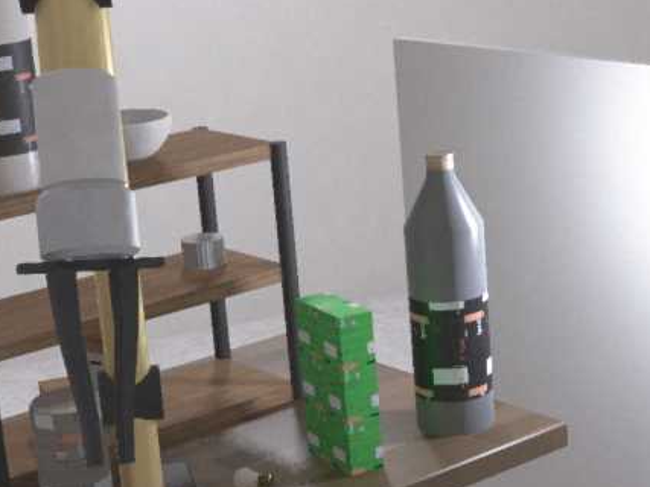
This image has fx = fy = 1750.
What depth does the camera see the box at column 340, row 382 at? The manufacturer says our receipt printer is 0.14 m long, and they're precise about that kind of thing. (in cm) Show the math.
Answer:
Physical size ~ 18.8 cm
Edge pixels: (332, 295), (347, 472)
Size in pixels = sqrt((347 - 332)**2 + (472 - 295)**2) = 178 px
Depth = focal length * physical size / size in pixels = 1750 * 18.8 / 178 = 184.8 cm
